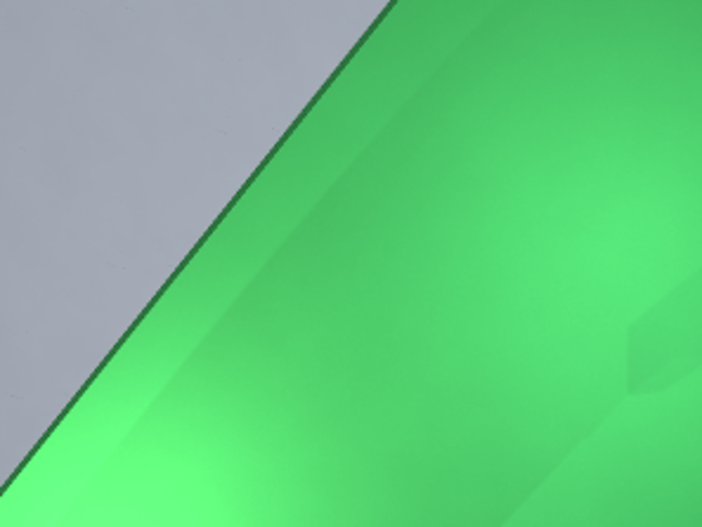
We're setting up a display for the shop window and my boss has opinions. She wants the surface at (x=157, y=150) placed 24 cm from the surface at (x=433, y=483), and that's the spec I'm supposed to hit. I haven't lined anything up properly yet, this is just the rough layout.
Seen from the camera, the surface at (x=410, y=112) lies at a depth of 21 cm.
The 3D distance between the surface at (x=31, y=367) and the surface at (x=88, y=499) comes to 99 cm.
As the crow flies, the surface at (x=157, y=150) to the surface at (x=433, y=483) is 97 cm.
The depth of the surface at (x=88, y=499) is 22 cm.
